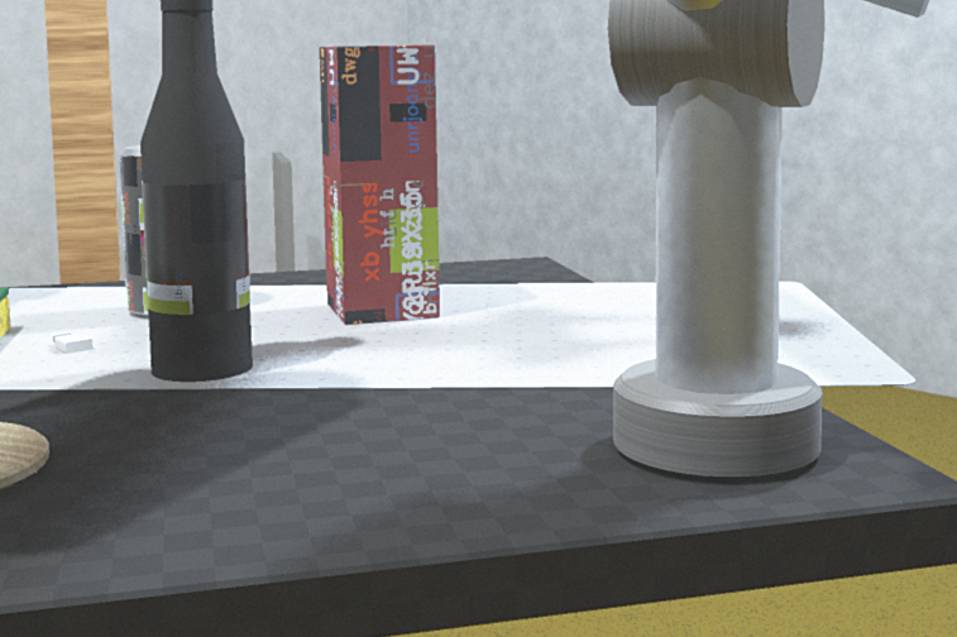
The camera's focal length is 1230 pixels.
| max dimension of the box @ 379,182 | 8 in |
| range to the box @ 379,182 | 33 in |
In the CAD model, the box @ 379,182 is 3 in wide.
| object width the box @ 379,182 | 3 in |
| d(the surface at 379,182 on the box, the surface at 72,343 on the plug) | 8 in |
